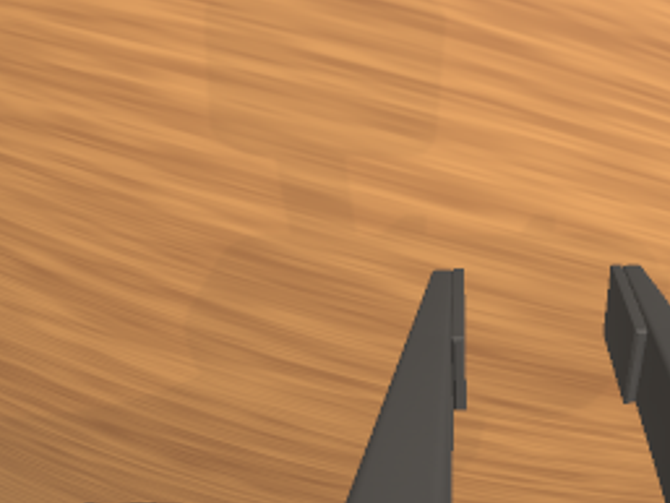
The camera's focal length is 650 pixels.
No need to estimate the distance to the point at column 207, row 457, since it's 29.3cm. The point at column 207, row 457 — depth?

Depth: 29.3cm.

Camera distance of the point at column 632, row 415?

That's 22.5cm.

